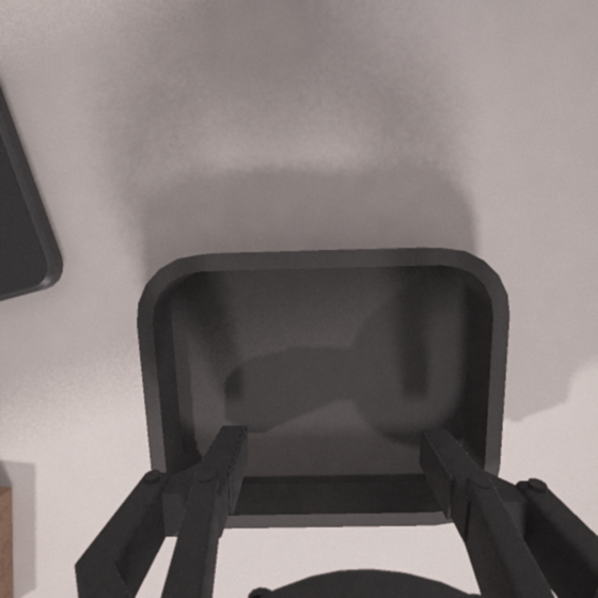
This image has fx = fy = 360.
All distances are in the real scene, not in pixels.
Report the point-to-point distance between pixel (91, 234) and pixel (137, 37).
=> around 7.3 cm
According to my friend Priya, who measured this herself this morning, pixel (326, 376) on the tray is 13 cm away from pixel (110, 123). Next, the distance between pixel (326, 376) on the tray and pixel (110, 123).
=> 13 cm
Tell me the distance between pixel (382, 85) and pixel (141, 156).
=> around 9.6 cm
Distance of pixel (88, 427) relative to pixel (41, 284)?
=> around 6.5 cm
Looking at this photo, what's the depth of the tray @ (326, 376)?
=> around 14.9 cm
